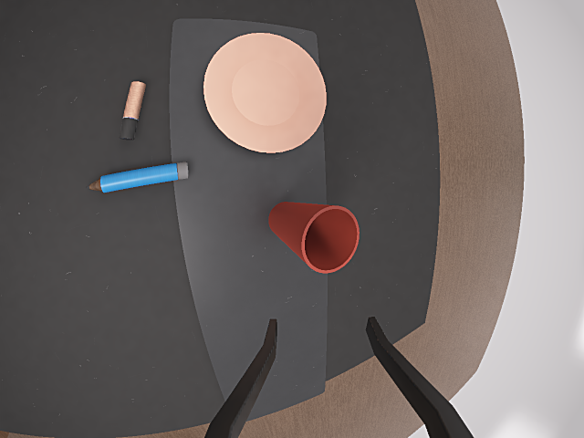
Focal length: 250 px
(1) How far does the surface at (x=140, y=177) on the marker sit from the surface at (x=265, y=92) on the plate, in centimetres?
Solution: 17.9
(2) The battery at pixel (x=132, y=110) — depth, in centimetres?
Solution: 21.5
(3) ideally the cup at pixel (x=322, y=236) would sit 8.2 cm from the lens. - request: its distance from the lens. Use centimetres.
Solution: 29.4
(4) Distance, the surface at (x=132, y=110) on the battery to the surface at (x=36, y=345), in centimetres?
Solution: 36.6
